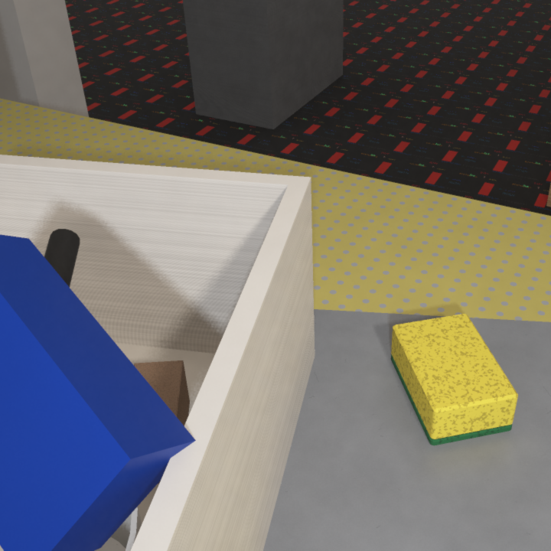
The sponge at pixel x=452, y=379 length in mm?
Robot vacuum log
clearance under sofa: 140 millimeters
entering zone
approximately 103 millimeters
